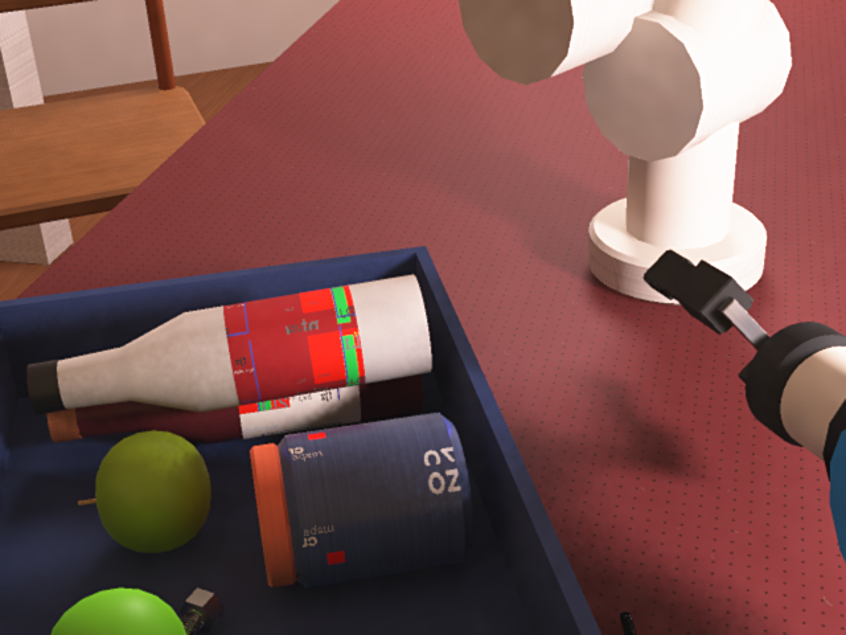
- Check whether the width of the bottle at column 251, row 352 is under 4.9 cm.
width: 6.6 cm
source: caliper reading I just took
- nope
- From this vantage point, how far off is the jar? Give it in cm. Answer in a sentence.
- The camera is 71.3 cm from the jar.
